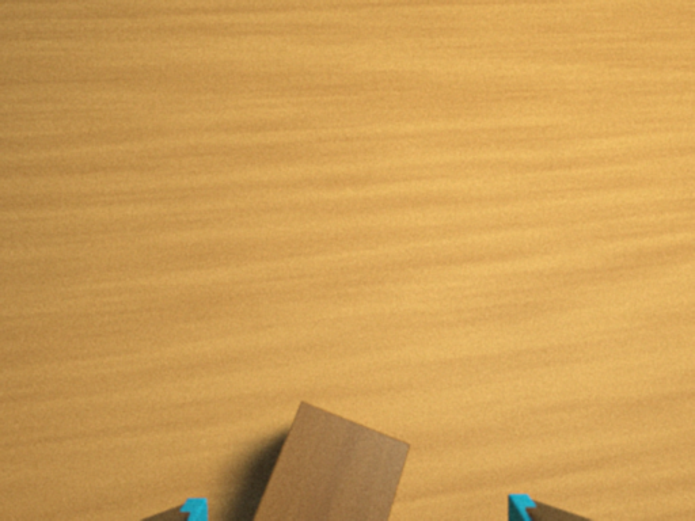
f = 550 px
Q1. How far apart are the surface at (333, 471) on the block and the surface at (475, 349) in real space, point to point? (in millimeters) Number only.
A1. 80

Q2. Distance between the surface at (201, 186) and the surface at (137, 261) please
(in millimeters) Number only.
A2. 40

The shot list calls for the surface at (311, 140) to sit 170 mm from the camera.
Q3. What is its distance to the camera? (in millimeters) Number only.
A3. 239

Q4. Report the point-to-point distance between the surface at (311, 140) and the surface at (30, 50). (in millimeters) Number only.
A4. 131

